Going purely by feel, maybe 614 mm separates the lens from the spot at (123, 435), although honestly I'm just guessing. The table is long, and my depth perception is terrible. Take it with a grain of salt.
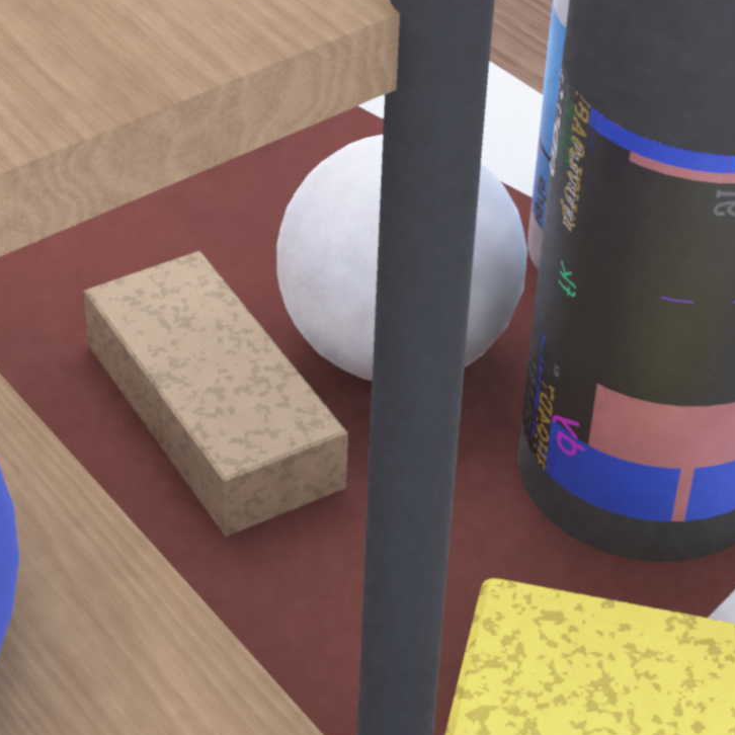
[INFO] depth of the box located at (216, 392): 537 mm
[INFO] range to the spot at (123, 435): 555 mm
